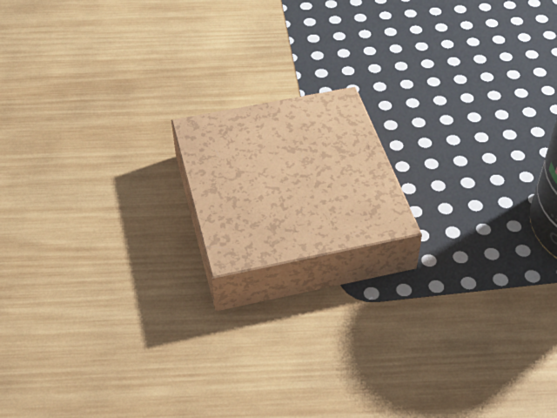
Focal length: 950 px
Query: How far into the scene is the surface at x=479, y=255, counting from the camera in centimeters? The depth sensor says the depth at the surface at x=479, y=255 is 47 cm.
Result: 47 cm.
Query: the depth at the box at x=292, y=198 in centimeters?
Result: Approximately 45.9 cm.
